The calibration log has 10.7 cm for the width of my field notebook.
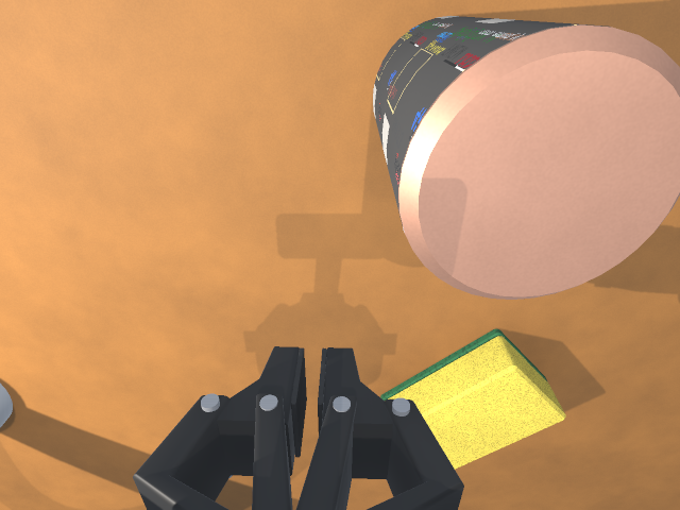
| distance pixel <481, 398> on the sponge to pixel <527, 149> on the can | 21.3 cm |
